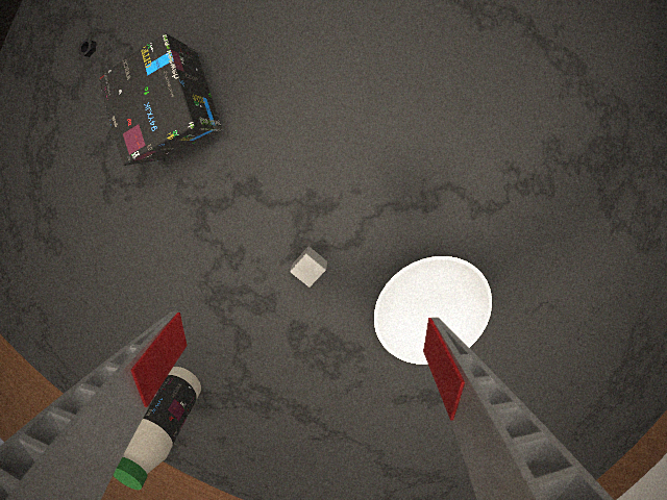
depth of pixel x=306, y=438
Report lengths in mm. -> 333
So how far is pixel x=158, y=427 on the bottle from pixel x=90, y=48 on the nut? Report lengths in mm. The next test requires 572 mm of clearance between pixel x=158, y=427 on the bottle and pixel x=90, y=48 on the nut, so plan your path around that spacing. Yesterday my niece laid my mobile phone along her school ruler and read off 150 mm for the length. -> 348
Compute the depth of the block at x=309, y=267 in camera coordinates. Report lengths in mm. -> 247
